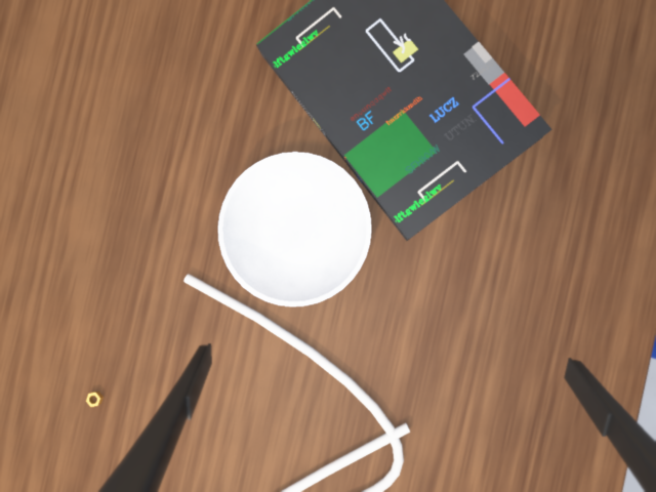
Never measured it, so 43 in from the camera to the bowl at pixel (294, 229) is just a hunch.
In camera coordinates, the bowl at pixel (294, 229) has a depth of 16 in.
